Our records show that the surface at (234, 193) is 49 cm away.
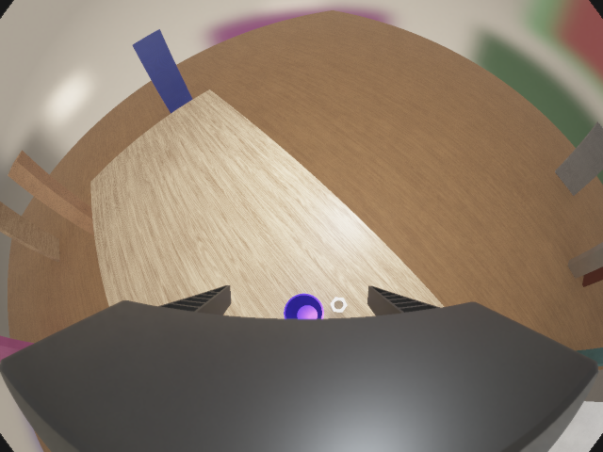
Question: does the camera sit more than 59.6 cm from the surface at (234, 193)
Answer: Nope

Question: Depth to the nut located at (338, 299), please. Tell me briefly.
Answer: It's 36.3 cm away.

